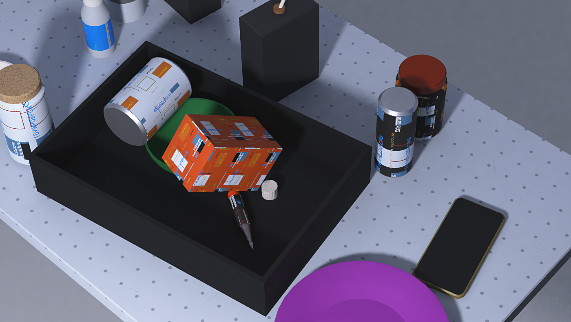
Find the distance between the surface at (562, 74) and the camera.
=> 3.05 m
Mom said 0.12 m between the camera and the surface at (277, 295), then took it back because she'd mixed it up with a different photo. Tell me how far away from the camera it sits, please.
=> 1.53 m
